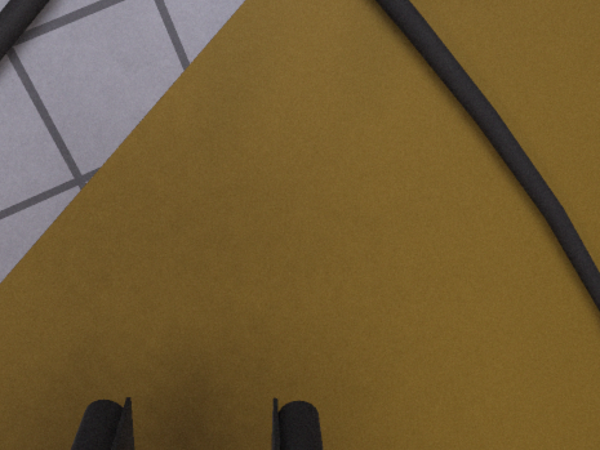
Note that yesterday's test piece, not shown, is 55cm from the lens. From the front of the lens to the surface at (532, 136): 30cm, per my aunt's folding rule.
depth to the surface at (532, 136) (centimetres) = 30
